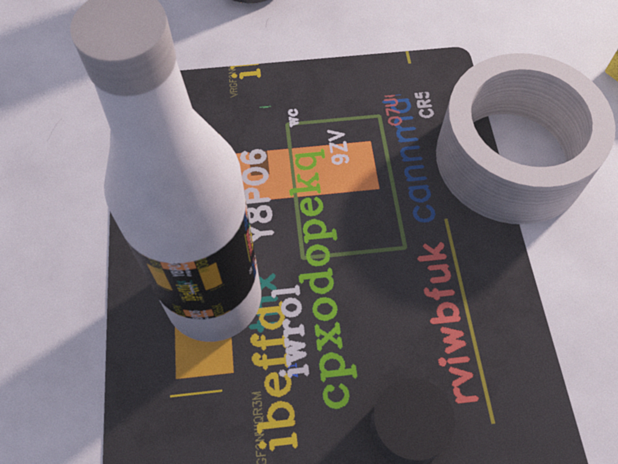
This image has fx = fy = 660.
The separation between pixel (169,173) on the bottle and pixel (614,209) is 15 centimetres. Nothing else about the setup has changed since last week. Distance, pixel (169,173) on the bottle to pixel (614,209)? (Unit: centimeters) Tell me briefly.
It comes to 15 centimetres.
